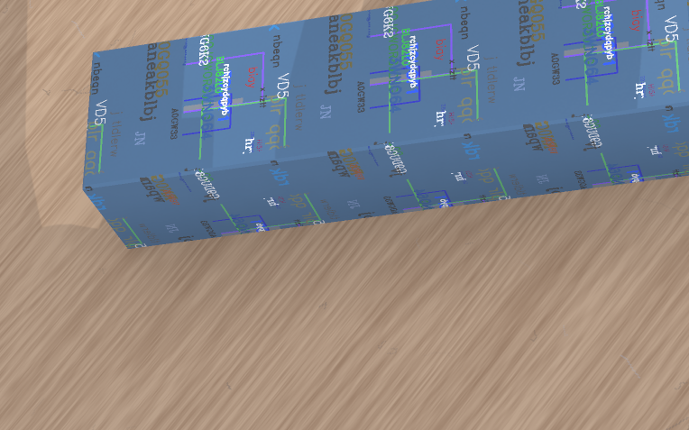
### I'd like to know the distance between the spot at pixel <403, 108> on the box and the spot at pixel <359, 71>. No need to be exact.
Looks like 0.02 m.

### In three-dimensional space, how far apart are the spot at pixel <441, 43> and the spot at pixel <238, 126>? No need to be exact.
0.06 m

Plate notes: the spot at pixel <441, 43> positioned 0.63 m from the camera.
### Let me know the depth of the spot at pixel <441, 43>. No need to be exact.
Depth: 0.63 m.

